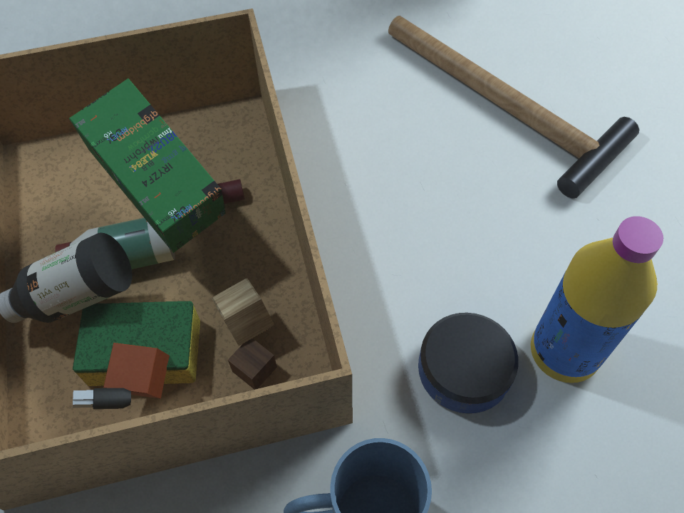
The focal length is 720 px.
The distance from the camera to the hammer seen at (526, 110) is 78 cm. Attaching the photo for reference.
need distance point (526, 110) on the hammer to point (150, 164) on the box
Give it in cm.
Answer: 40.5 cm.
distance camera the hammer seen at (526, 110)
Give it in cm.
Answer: 78 cm.
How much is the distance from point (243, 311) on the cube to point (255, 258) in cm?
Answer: 10.6 cm.
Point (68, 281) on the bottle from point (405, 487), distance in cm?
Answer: 32.8 cm.
